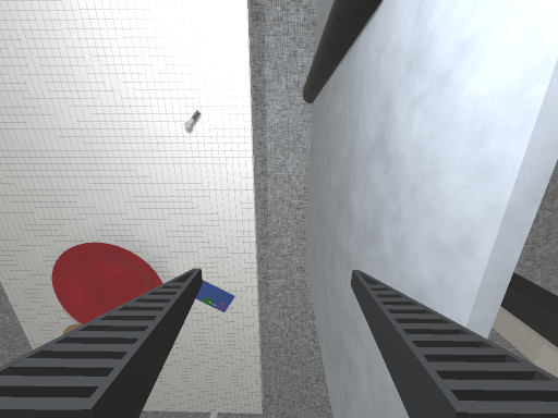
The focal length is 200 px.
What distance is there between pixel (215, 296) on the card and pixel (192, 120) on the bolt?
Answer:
Approx. 36 cm
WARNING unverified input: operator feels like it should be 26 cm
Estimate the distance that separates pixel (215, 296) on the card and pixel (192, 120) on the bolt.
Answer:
Approx. 36 cm
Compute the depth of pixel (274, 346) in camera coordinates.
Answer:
Approx. 148 cm
